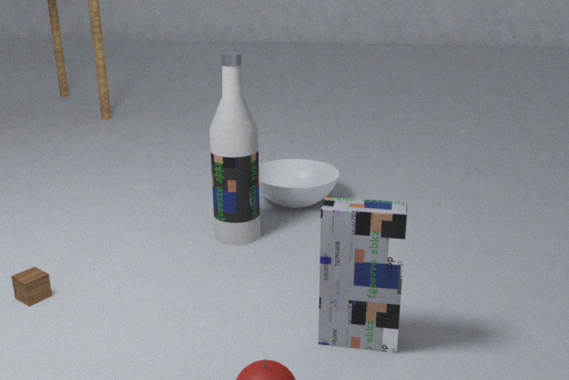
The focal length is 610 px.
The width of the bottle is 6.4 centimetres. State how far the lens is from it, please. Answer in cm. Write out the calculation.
Physical size ≈ 6.4 cm (given)
Endpoints: (210, 149), (257, 148)
Size in pixels = √((257 - 210)² + (149 - 148)²) = 47 px
Distance from the camera = focal length × physical size / size in pixels = 610 × 6.4 / 47 = 83.1 cm
